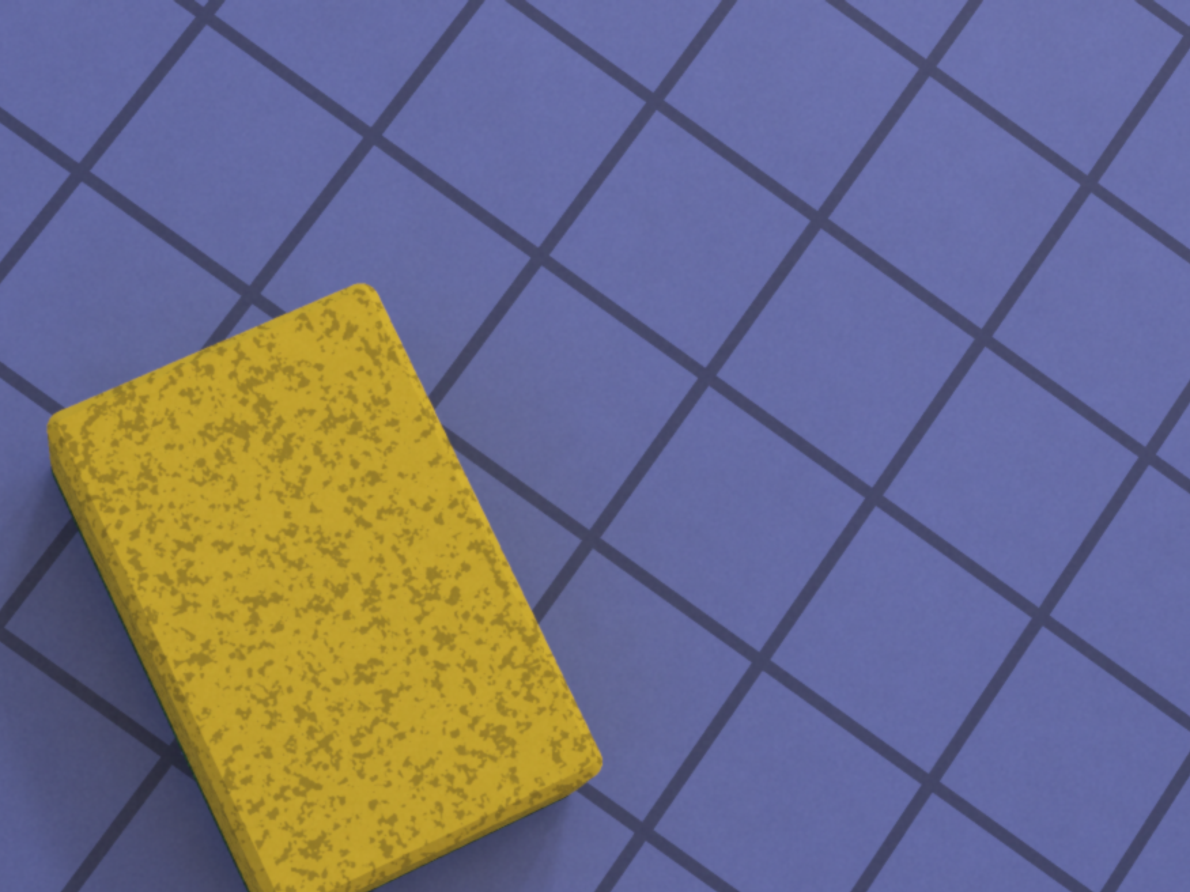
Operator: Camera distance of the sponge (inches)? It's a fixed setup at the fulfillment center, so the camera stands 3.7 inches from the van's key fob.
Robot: 21.5 inches.
